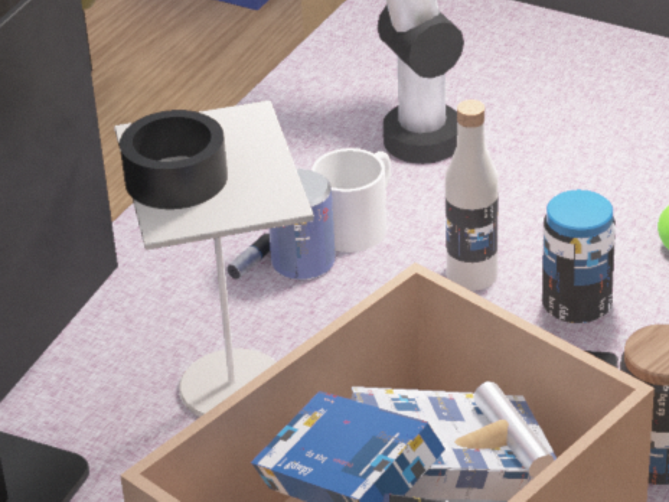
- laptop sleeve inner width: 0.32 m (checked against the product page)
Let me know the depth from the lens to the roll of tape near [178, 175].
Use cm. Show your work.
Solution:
Actual size ≈ 9.7 cm
Opposite edges: (123, 164), (225, 154)
Apparent size = sqrt((225 - 123)^2 + (164 - 154)^2) = 102 px
Focal length ≈ 1970 px
Depth = focal length * actual size / apparent size = 1970 * 9.7 / 102 = 187.3 cm
